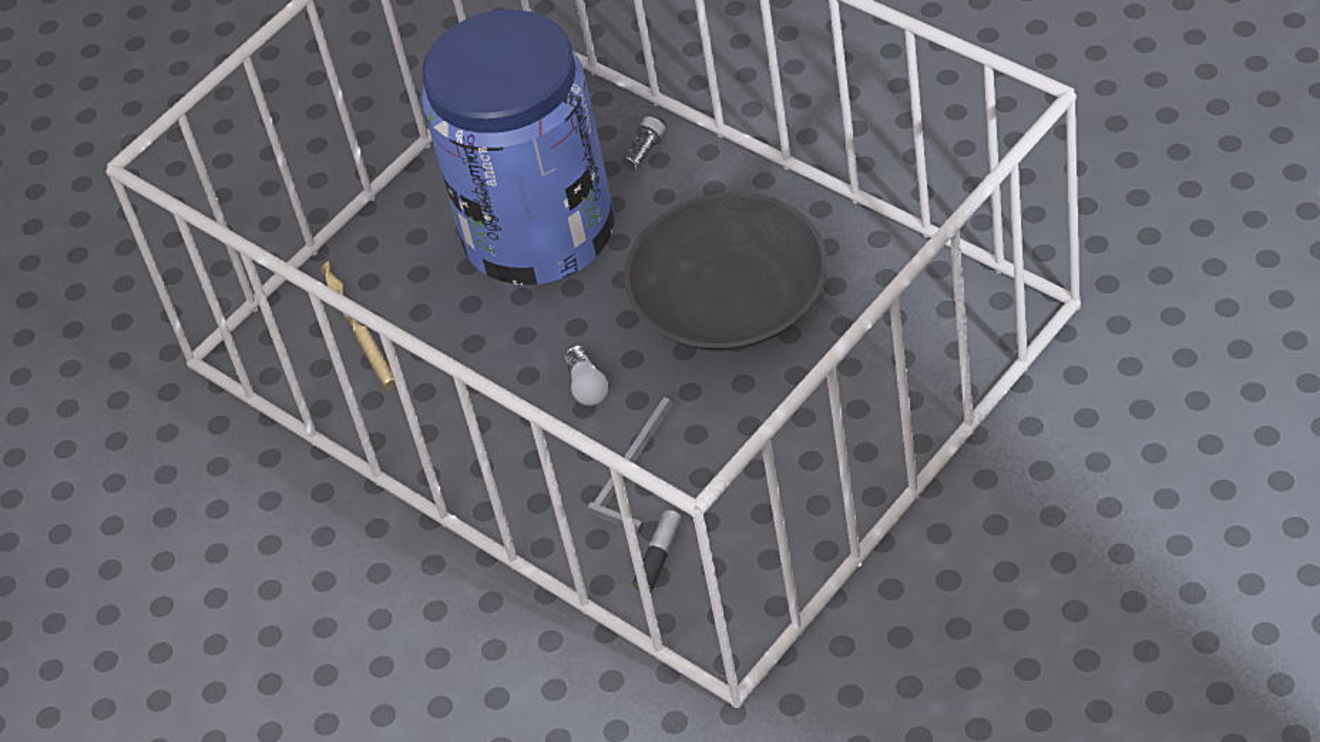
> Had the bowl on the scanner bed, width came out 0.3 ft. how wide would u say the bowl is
0.3 ft, as you mentioned.
